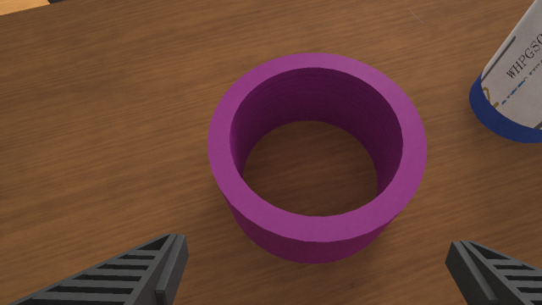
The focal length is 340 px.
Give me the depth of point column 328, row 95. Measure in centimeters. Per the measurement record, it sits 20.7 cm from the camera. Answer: 20.7 cm.
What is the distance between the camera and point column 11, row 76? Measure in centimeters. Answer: Approximately 26.8 cm.
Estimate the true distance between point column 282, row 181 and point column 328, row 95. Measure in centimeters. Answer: Approximately 6.1 cm.
